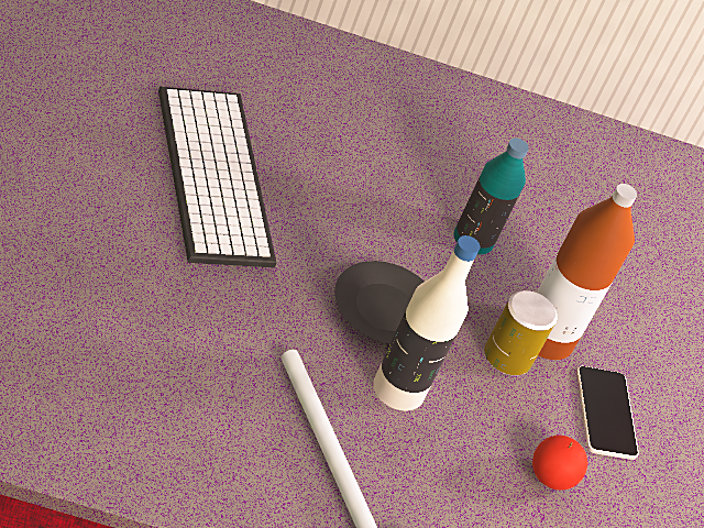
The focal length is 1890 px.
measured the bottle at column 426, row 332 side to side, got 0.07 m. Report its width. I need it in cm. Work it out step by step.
Real span ≈ 7.0 cm (from the question)
No estimate is needed, so the answer is 7.0 cm.
